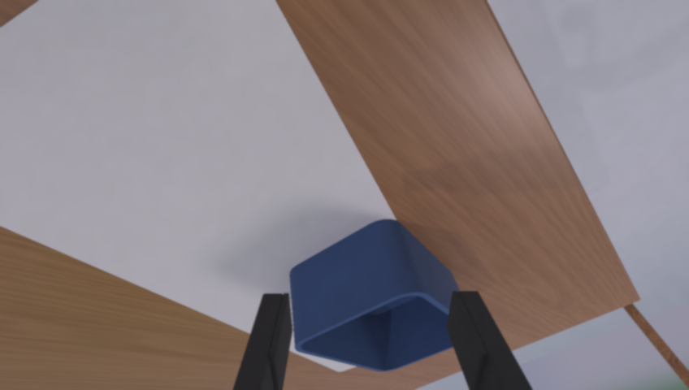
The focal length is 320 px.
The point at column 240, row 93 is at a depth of 6.7 inches.
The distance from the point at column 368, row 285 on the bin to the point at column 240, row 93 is 6.3 inches.
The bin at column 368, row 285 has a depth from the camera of 9.6 inches.
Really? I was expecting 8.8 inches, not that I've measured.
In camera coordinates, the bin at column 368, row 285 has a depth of 9.6 inches.
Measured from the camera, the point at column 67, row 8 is 5.2 inches away.
